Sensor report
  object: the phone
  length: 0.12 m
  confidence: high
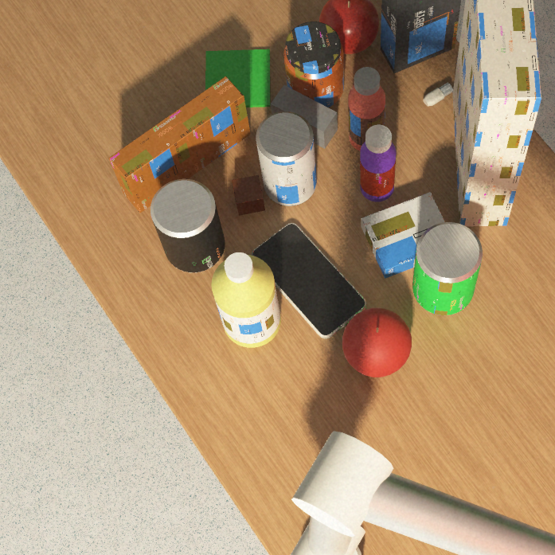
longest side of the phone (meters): 0.12
